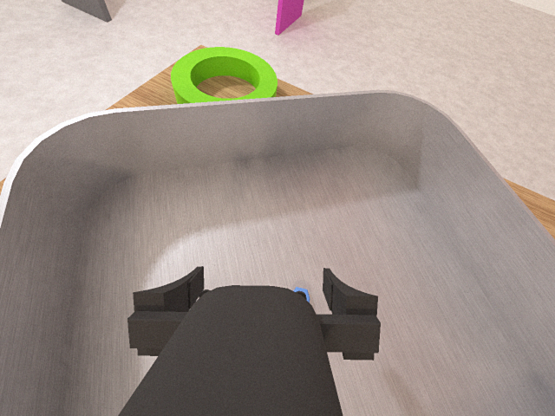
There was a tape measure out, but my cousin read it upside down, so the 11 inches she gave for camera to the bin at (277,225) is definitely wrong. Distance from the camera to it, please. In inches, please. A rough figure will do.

Somewhere near 8 inches.

